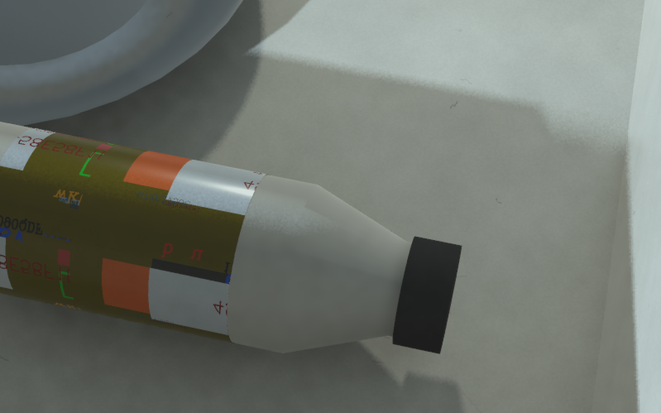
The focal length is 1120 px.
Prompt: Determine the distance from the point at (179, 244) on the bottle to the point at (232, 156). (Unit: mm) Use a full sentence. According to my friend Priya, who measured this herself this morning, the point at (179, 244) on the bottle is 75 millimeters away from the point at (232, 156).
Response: Measured point to point, the point at (179, 244) on the bottle and the point at (232, 156) are 75 millimeters apart.

